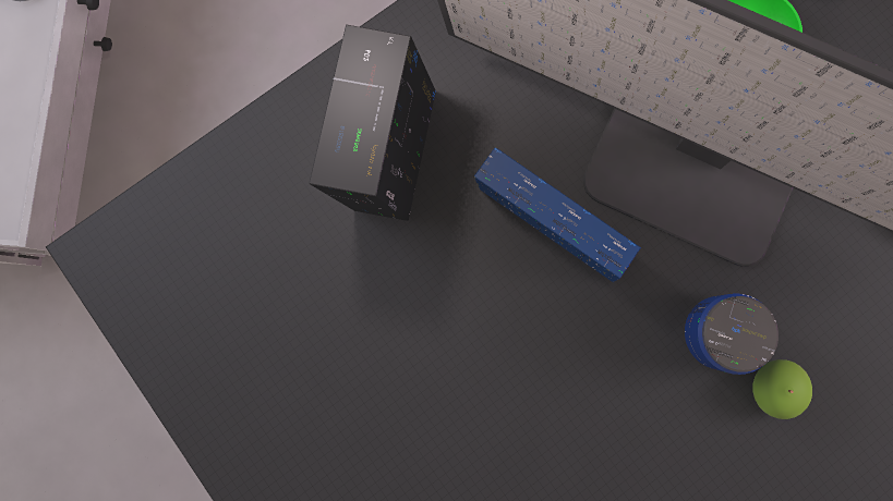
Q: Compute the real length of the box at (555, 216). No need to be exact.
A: Approximately 18 centimeters.
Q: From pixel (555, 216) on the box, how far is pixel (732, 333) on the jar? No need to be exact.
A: That's roughly 21 centimeters.
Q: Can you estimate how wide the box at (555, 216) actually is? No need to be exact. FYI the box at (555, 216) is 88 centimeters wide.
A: That 88 centimeters doesn't fit this picture. I'd estimate 4 centimeters.
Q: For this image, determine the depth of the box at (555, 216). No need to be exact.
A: About 96 centimeters.
